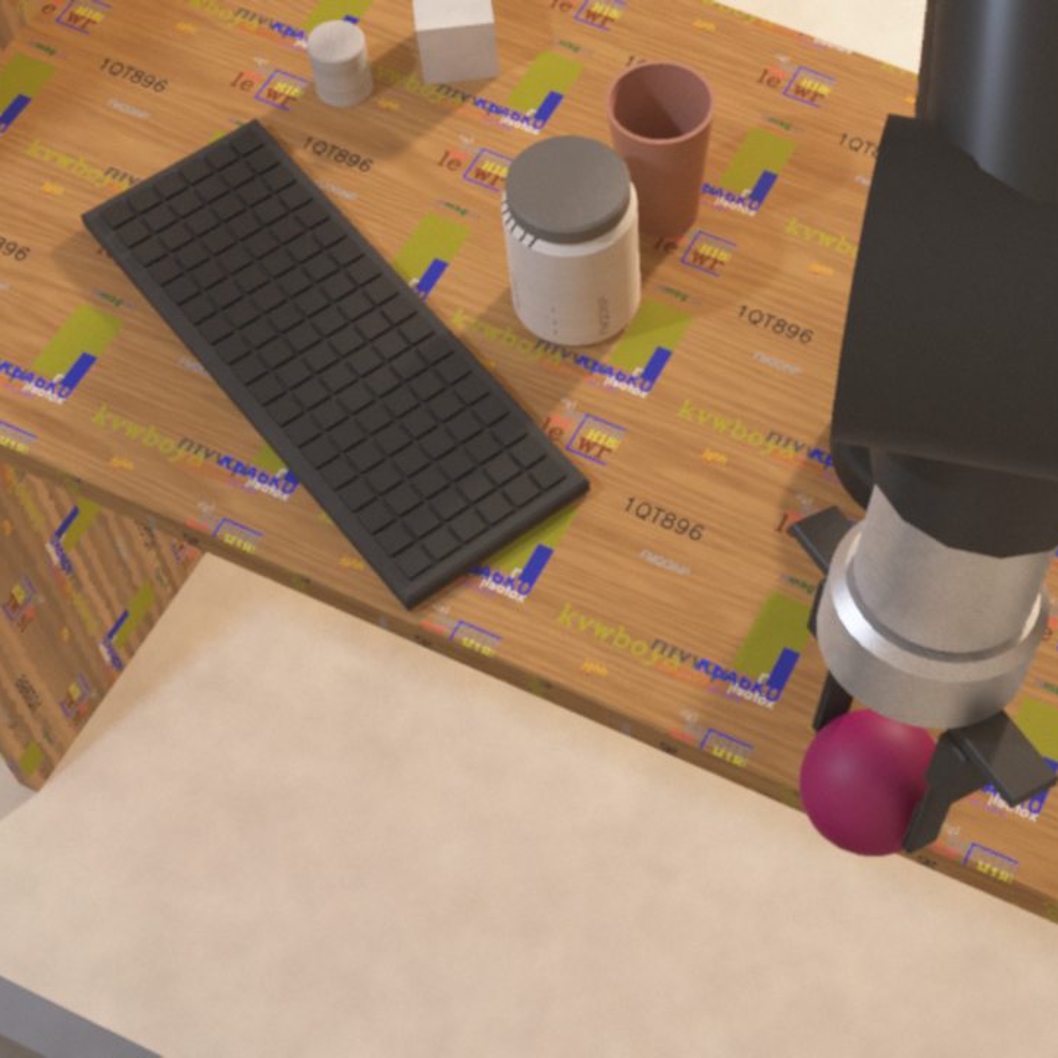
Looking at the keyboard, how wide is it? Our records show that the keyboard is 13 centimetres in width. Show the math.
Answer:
Real size ≈ 13.0 cm (given)
No estimate is needed, so the answer is 13.0 cm.
